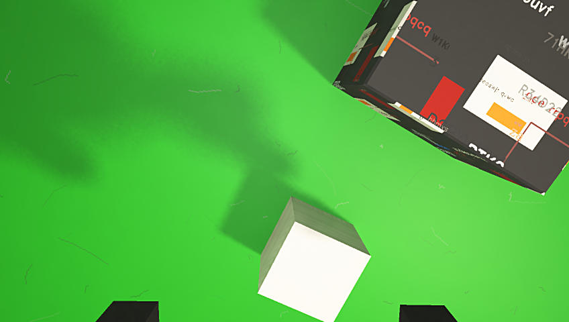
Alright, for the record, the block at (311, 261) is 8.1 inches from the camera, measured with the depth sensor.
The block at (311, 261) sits 8.1 inches from the camera.
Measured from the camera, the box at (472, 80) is 6 inches away.
